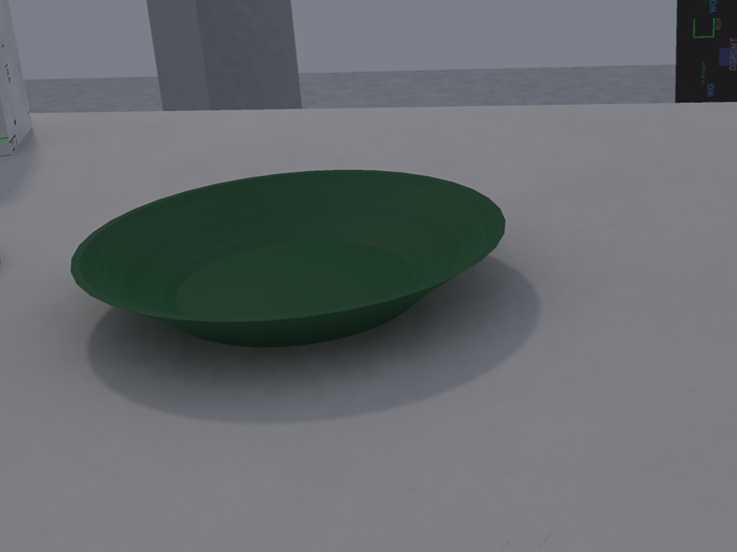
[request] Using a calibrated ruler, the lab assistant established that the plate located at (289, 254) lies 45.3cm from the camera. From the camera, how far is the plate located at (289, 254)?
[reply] 45.3cm
